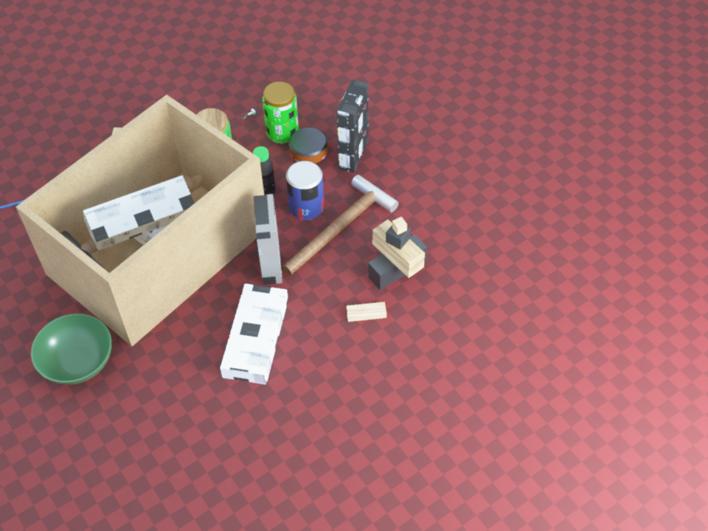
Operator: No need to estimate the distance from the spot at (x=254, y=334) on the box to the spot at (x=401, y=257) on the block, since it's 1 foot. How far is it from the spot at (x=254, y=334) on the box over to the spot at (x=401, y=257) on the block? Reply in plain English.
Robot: 1 foot
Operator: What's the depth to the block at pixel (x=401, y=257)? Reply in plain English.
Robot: That's 6.2 feet.
